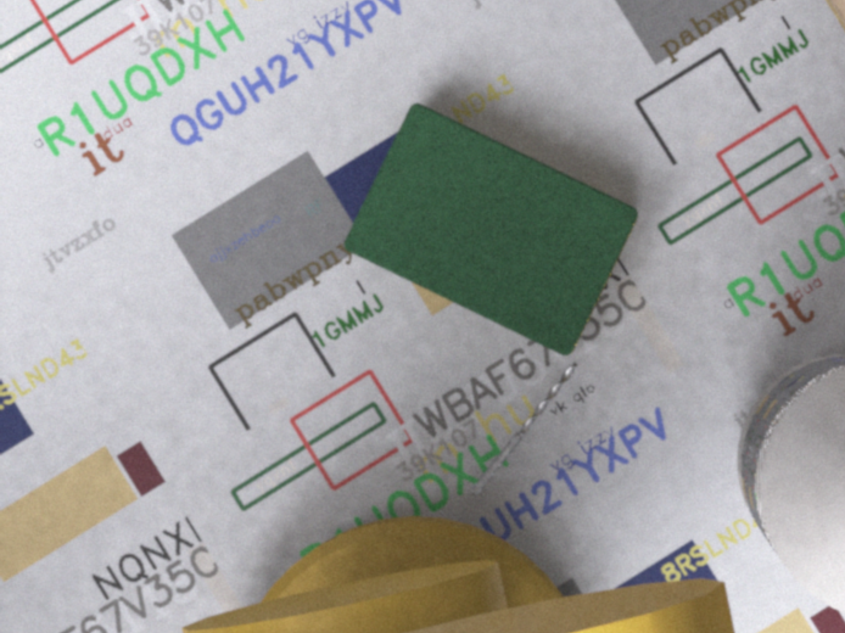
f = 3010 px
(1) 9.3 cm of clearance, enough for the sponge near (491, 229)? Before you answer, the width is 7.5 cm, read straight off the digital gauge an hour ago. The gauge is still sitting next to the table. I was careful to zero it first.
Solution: Yes.
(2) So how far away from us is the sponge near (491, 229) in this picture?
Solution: 139.6 cm.
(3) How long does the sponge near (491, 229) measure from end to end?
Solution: 11.7 cm.
